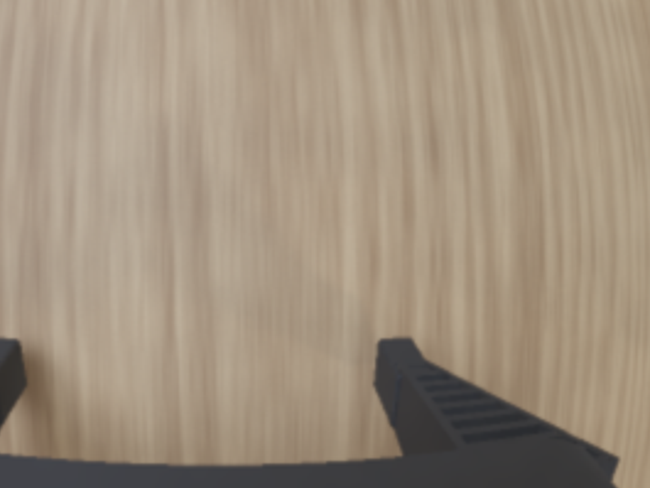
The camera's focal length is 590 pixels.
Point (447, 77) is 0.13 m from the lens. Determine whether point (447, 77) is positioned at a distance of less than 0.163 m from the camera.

yes

